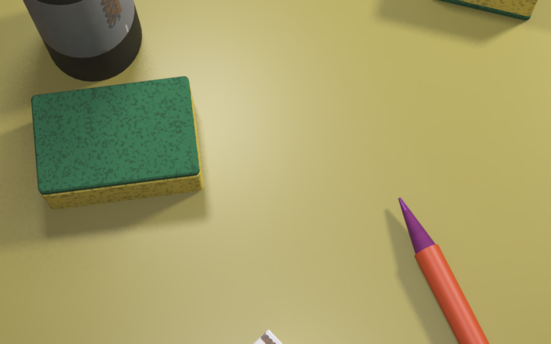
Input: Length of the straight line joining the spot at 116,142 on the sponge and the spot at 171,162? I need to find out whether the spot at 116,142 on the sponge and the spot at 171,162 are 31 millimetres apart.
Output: 35 millimetres
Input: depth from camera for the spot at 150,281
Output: 762 millimetres
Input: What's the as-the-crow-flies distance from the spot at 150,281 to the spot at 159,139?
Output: 85 millimetres
